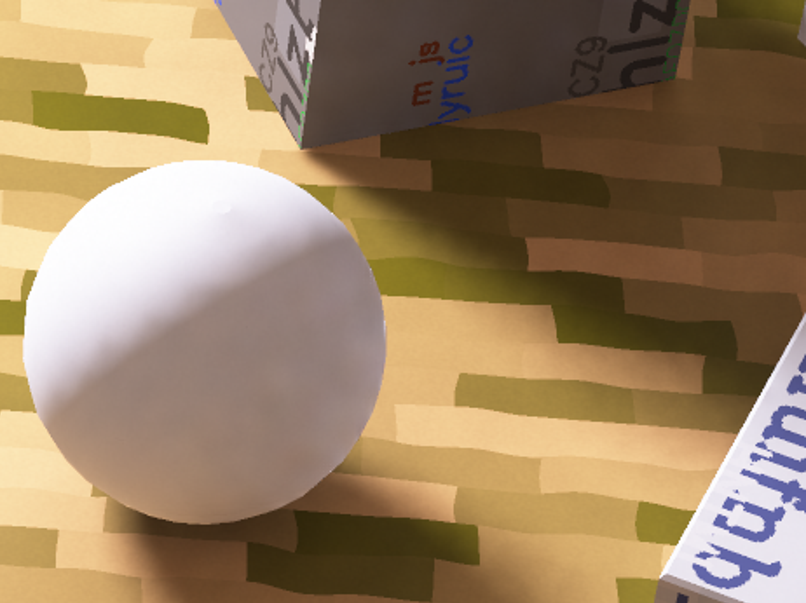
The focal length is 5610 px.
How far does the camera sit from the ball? 848 millimetres
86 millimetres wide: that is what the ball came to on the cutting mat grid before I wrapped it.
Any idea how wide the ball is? 86 millimetres
